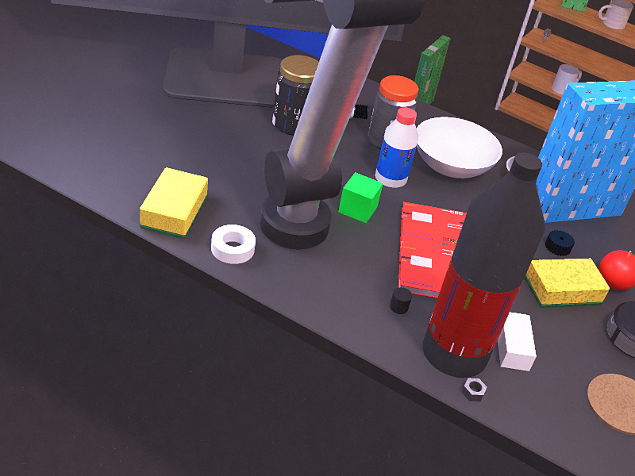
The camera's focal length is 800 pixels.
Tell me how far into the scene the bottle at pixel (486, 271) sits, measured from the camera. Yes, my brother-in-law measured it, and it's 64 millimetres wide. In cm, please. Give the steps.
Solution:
Physical span ≈ 6.4 cm (from the question)
Edges: (453, 252), (525, 276)
Span in the image = √((525 − 453)² + (276 − 252)²) = 76 px
Depth = focal length × physical span ÷ span in the image = 800 × 6.4 ÷ 76 = 67.4 cm
